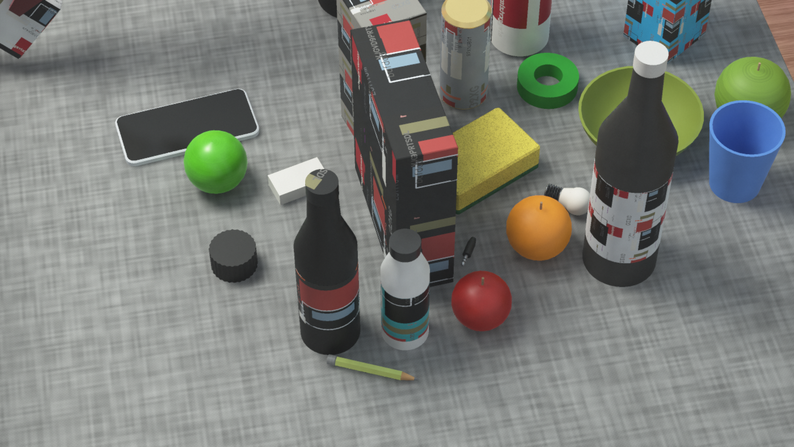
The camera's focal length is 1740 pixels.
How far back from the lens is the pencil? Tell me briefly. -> The camera is separated from the pencil by 1.7 m.
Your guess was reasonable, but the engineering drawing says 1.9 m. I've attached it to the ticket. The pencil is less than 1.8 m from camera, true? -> No
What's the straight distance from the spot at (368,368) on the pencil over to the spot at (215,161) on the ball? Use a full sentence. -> Measured point to point, the spot at (368,368) on the pencil and the spot at (215,161) on the ball are 0.3 m apart.
